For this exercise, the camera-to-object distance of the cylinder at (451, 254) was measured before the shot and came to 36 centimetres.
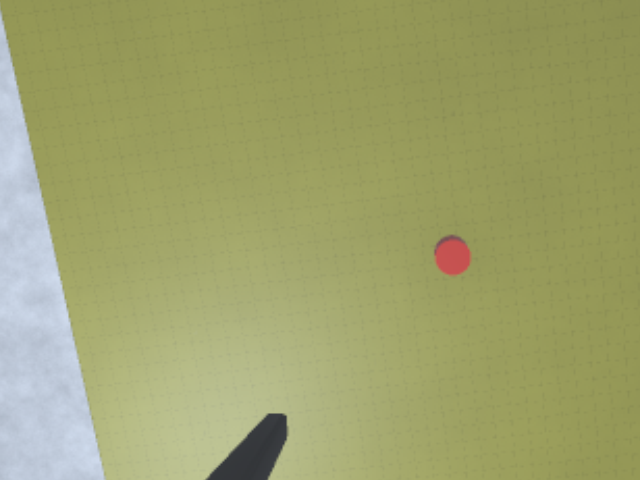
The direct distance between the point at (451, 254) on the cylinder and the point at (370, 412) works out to 12.8 centimetres.
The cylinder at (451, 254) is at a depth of 36 centimetres.
